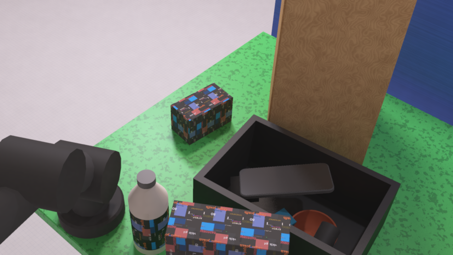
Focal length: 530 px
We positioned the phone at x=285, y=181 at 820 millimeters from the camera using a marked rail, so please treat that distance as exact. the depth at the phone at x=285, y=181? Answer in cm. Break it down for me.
Depth = 82.0 cm (your figure)
There's nothing to calculate: the depth is 82.0 cm.
